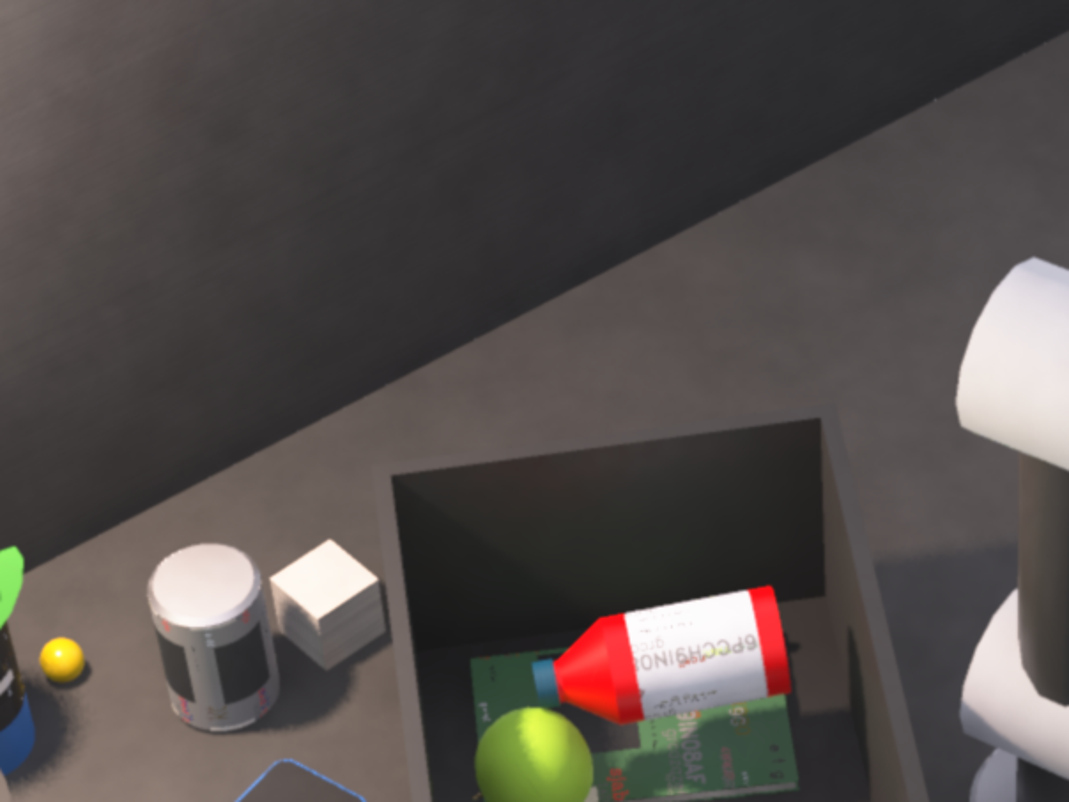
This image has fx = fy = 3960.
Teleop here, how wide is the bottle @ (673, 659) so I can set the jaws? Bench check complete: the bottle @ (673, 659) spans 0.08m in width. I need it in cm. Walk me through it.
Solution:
Real size = 8.0 cm (from the question)
Answer: 8.0 cm
